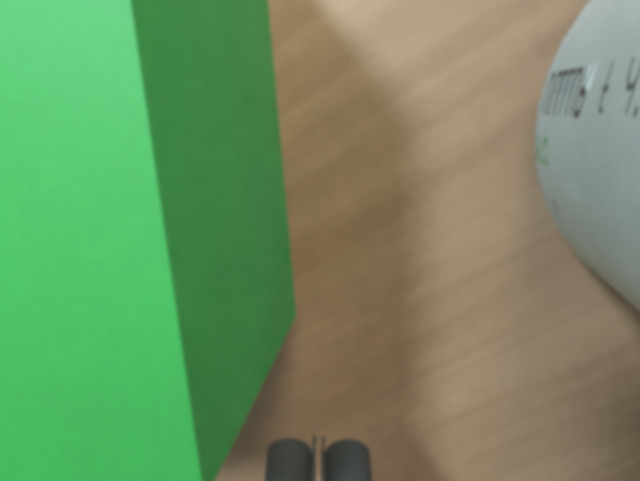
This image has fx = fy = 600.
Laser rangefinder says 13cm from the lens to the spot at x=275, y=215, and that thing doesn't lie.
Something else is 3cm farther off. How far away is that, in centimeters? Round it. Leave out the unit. 16
